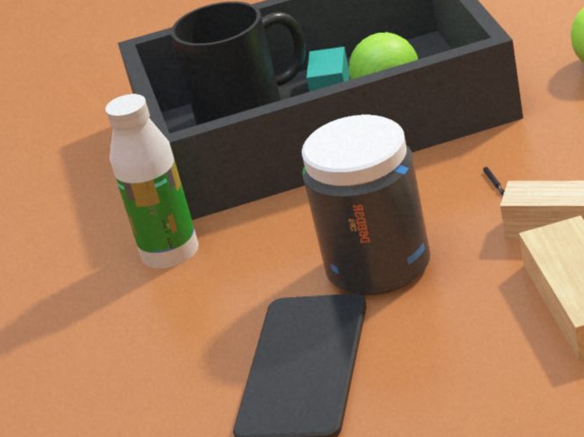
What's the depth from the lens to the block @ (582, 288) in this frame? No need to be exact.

105 cm

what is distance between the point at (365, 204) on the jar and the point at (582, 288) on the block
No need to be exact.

16 cm

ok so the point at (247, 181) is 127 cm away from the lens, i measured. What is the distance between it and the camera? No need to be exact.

127 cm

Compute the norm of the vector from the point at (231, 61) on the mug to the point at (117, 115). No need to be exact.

18 cm

